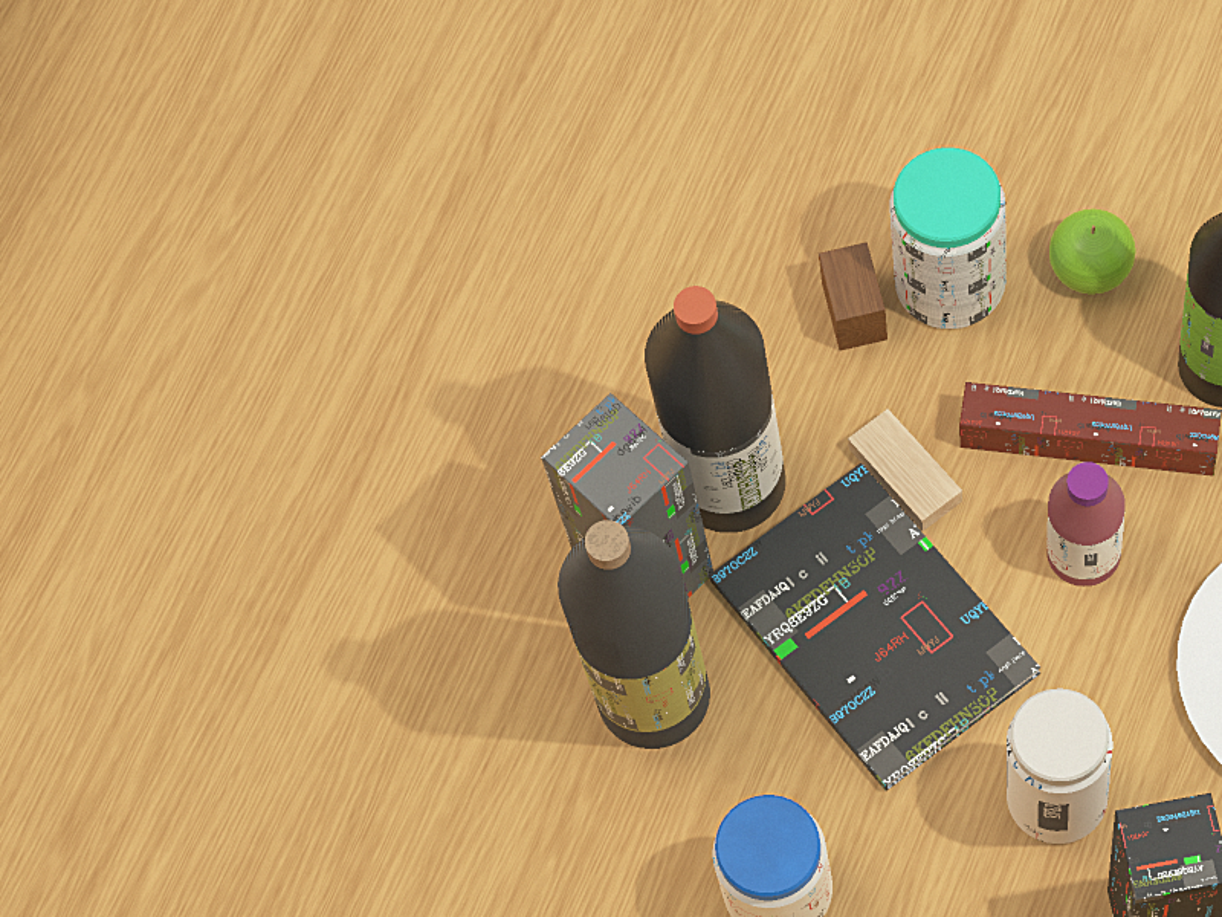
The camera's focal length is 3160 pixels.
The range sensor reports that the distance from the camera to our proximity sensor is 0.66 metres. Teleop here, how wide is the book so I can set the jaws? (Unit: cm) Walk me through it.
Distance ≈ 242.6 cm
Edges: (799, 687), (947, 563)
Apparent size = sqrt((947 - 799)^2 + (687 - 563)^2) = 193 px
Actual size = distance * apparent size / focal length = 242.6 * 193 / 3160 = 14.8 cm
